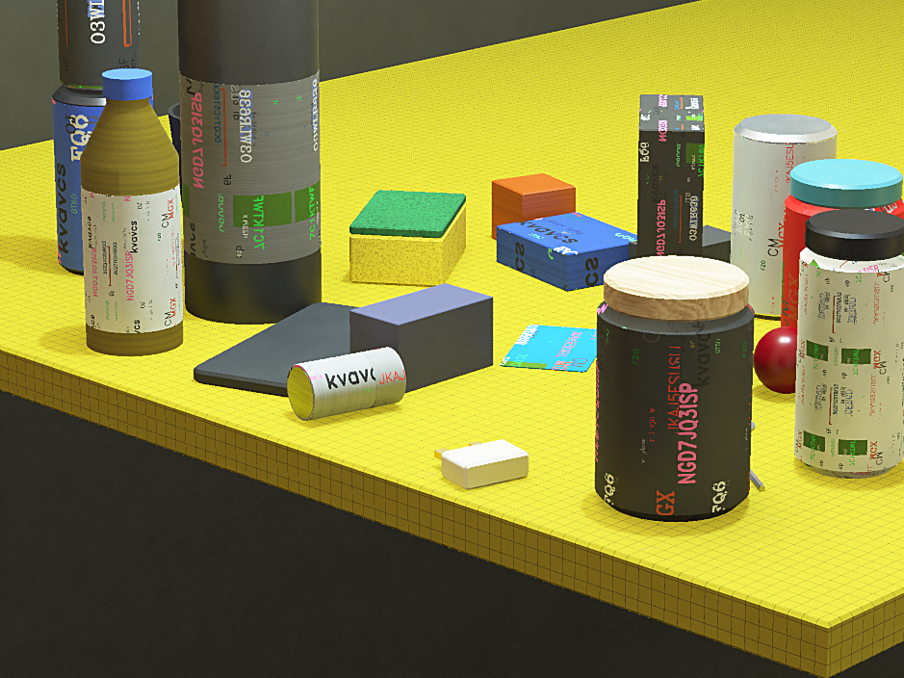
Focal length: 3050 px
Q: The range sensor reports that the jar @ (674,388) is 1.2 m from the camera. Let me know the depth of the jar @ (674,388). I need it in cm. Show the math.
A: Depth ≈ 120.0 cm (as stated)
There's nothing to calculate: the depth is 120.0 cm.
